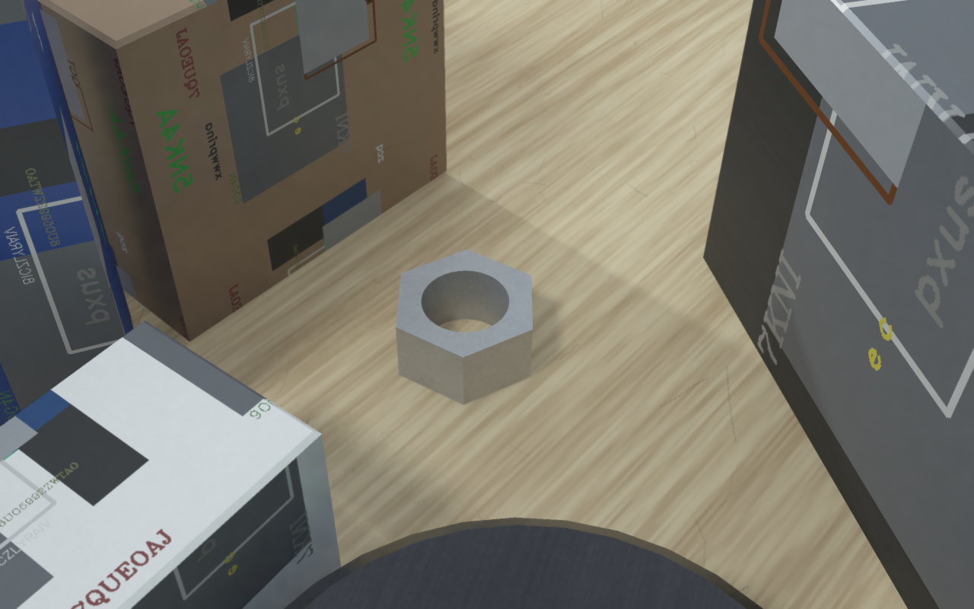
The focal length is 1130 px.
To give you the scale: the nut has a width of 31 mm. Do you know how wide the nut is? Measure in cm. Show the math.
True size = 3.1 cm, as given
There's nothing to calculate: the width is 3.1 cm.
